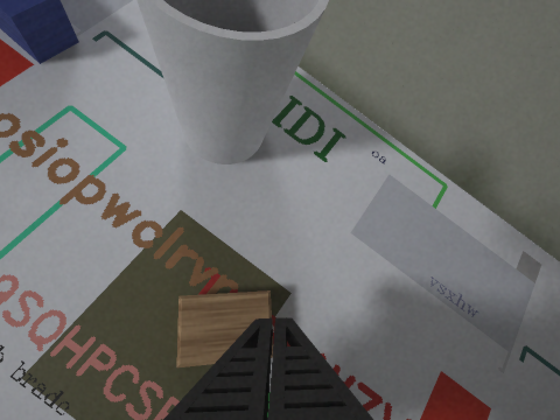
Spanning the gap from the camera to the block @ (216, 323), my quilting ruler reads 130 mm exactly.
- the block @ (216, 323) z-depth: 130 mm
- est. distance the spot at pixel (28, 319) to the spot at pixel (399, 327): 146 mm
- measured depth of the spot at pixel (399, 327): 155 mm
